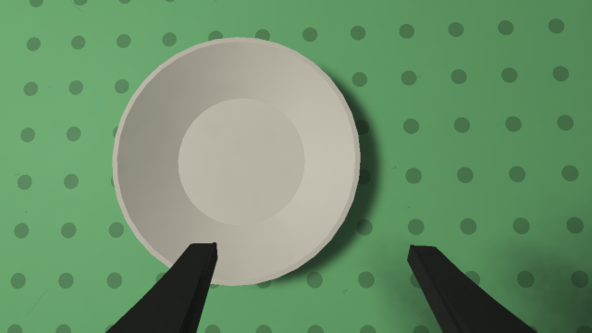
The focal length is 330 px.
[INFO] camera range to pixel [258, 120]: 21.8 centimeters
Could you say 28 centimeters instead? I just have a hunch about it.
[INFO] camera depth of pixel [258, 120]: 21.8 centimeters
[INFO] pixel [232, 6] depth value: 23.1 centimeters
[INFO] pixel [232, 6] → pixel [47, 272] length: 21.9 centimeters
